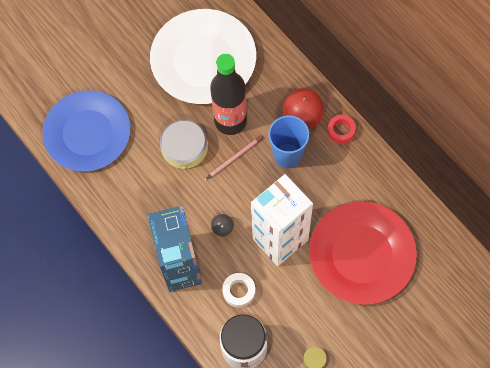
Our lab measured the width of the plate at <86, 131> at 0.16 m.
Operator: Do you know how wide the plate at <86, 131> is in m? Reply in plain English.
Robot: You said it's 0.16 m.
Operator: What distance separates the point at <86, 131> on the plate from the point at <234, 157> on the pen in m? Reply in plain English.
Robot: I get 0.28 m.
